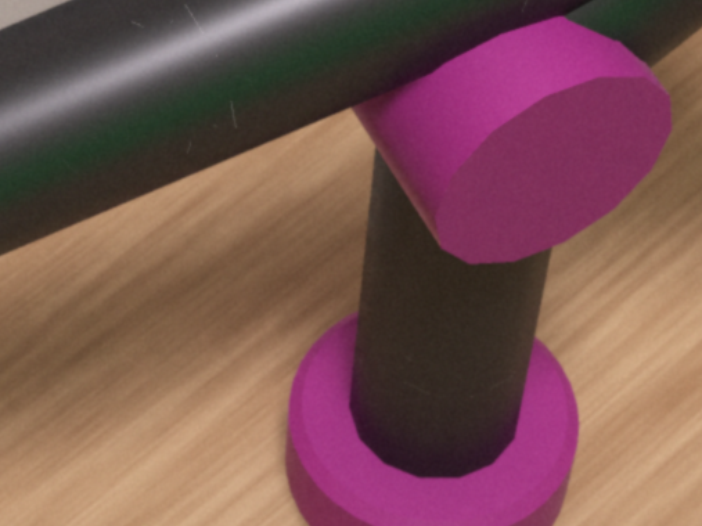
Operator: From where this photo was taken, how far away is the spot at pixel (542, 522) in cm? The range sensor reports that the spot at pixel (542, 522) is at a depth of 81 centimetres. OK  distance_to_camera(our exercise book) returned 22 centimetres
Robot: 81
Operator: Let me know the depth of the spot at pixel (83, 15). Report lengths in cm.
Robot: 63.4
